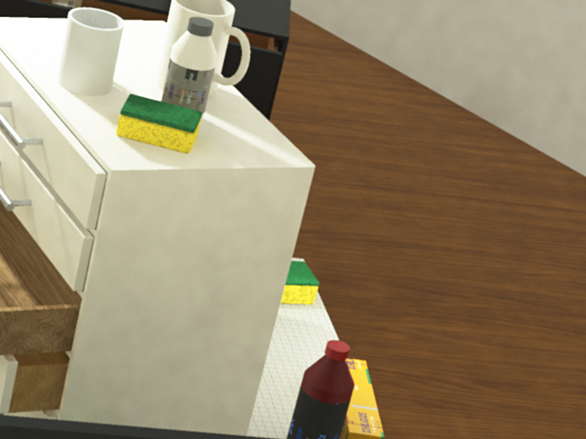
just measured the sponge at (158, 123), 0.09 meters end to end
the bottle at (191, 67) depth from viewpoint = 2.39 meters
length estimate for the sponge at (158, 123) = 0.09 meters
